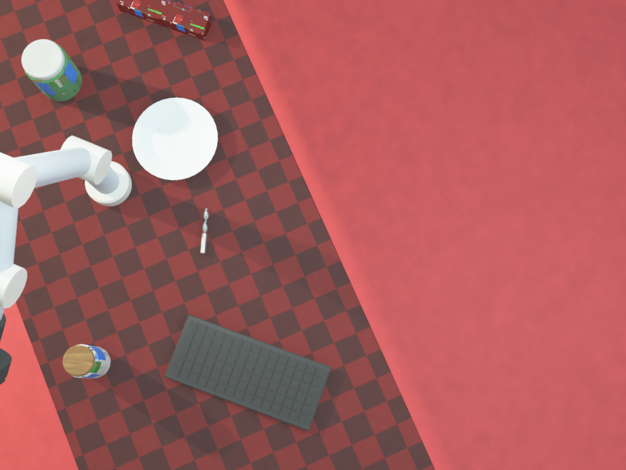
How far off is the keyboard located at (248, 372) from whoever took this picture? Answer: approx. 1.58m
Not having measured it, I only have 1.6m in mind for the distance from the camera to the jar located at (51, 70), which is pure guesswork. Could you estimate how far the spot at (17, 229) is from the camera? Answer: approx. 1.65m
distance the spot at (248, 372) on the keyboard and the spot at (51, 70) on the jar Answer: approx. 0.7m
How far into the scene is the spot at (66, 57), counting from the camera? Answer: approx. 1.6m
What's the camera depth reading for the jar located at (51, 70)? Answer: approx. 1.57m
